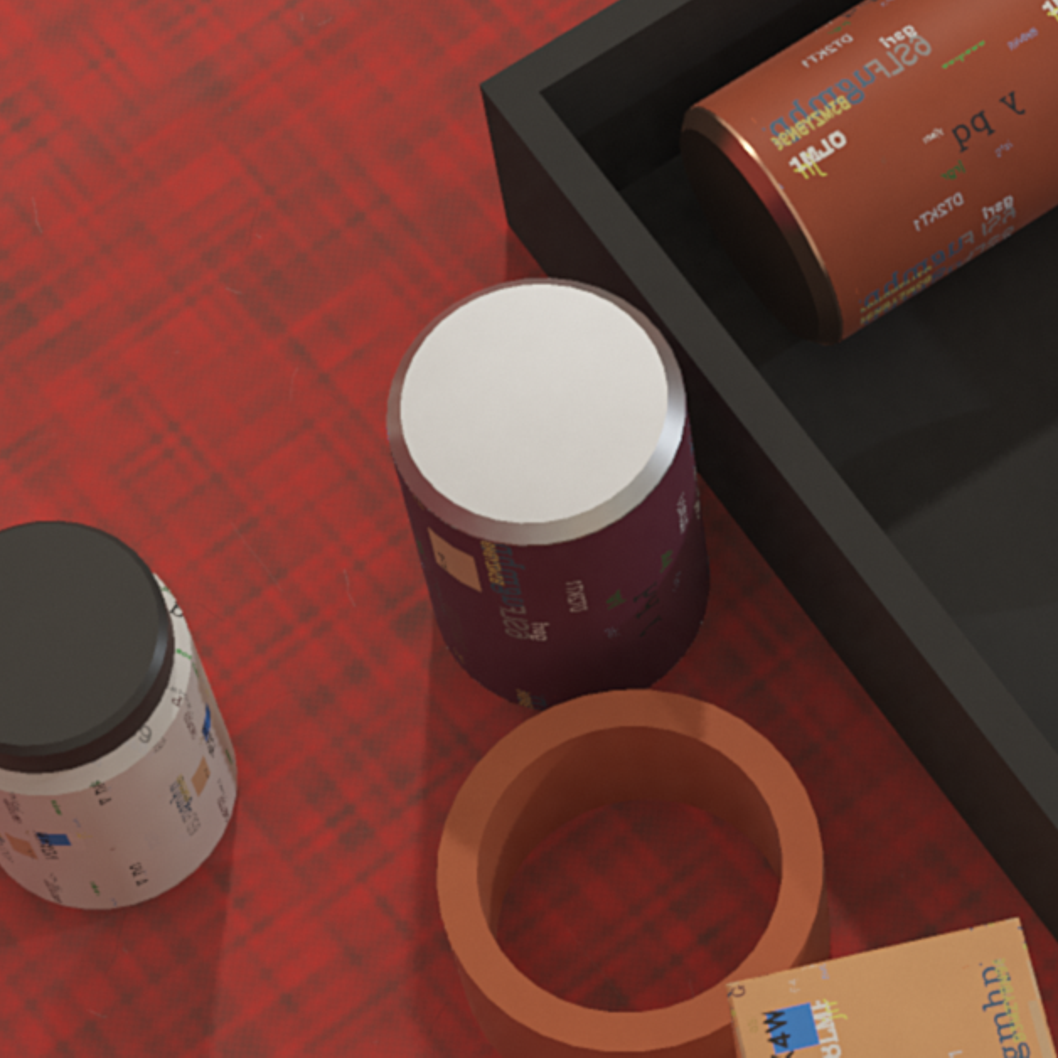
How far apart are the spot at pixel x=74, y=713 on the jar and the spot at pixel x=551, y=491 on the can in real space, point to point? about 127 millimetres
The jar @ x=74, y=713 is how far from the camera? about 1125 millimetres
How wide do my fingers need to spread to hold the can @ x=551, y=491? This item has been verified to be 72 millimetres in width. 72 millimetres
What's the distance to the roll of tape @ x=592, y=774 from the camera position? about 1202 millimetres
